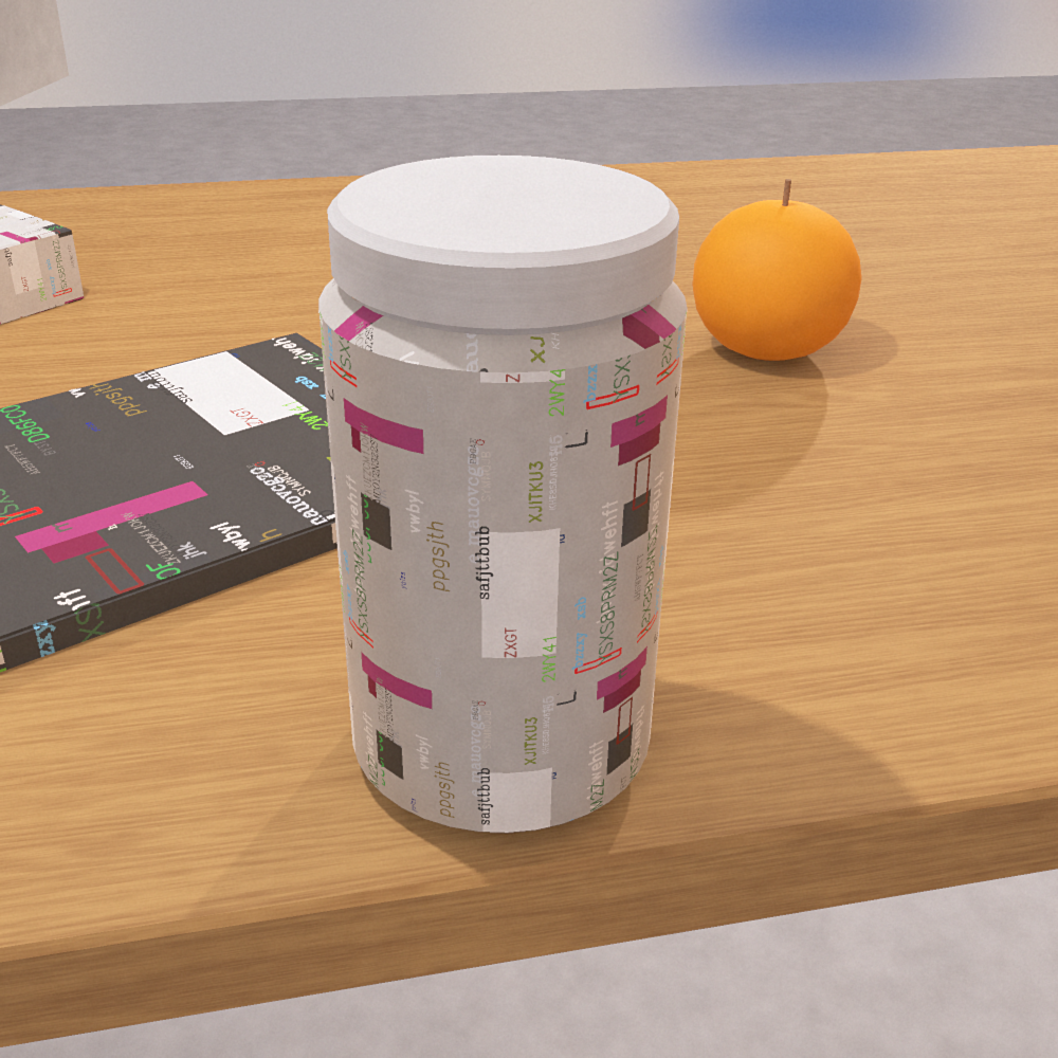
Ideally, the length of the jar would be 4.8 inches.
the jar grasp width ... 2.7 inches
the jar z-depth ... 8.9 inches
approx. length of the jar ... 5.7 inches
